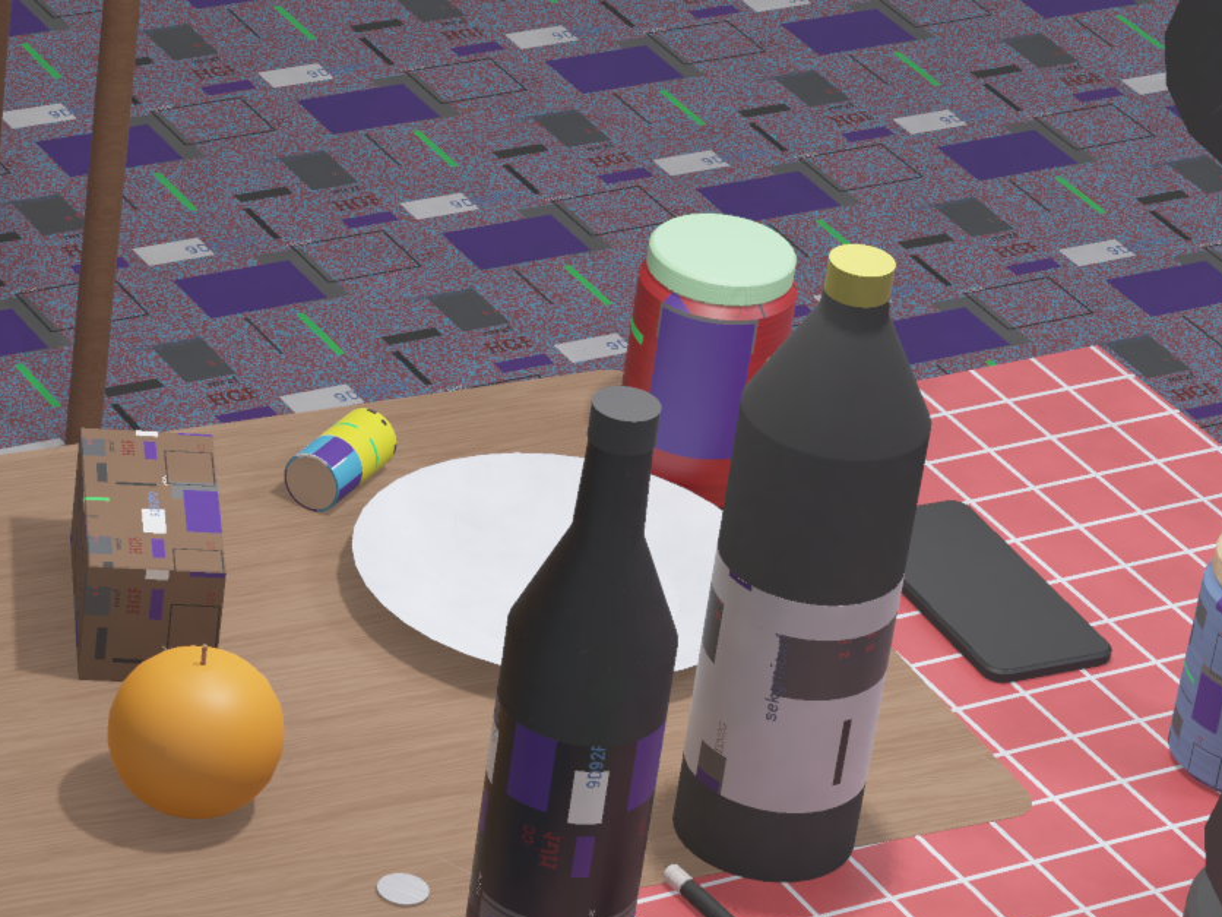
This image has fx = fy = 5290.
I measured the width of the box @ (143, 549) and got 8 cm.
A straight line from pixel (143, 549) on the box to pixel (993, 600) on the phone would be 49 cm long.
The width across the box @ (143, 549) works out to 8 cm.
